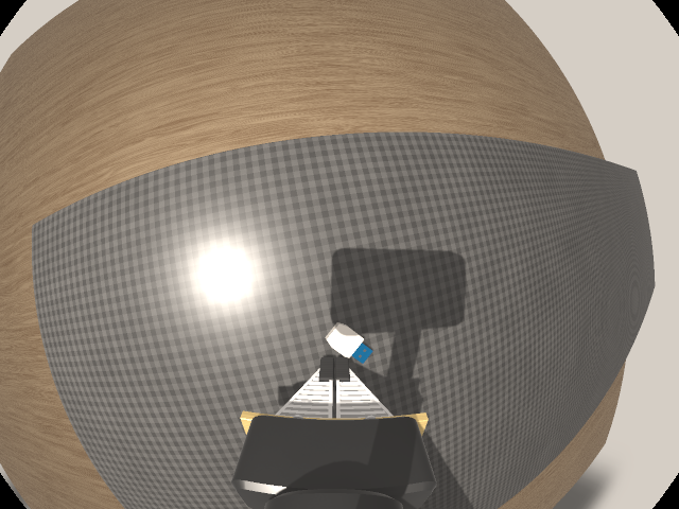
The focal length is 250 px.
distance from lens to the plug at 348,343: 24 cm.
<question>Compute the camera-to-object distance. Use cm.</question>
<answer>The distance between the lens and the plug at 348,343 is 24 cm.</answer>
